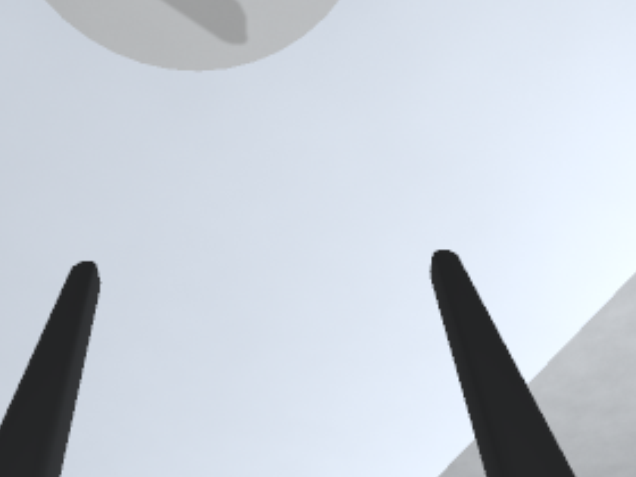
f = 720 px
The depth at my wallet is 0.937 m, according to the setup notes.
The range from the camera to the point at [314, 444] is 0.282 m.
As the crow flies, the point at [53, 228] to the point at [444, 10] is 0.122 m.
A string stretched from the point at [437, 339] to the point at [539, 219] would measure 0.056 m.
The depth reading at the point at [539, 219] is 0.209 m.
